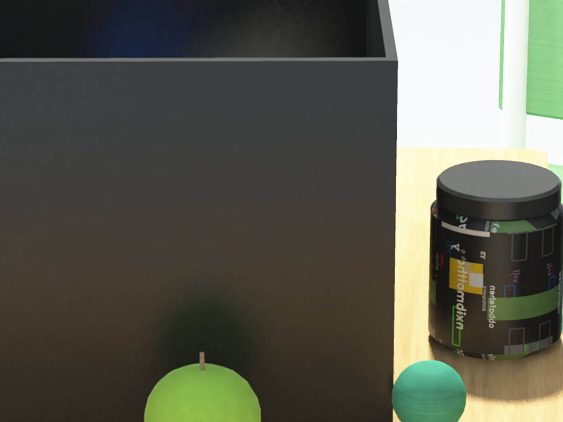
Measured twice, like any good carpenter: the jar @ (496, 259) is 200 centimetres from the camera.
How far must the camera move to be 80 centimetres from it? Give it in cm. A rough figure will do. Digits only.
120
